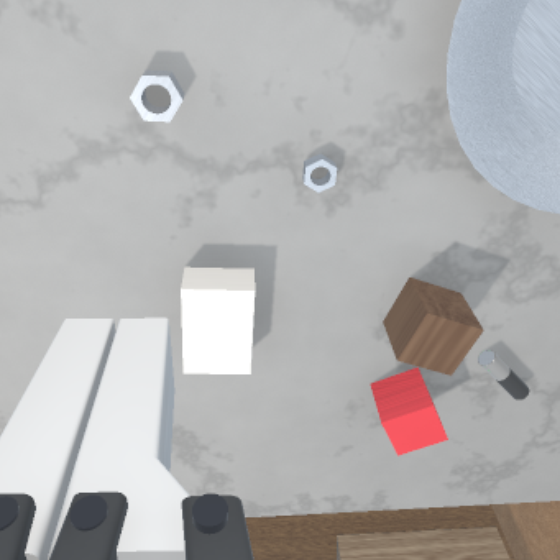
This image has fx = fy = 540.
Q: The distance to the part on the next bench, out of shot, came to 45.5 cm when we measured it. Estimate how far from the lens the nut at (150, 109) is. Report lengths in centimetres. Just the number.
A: 30.1
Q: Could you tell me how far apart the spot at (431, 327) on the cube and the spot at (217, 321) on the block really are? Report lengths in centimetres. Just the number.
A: 13.9
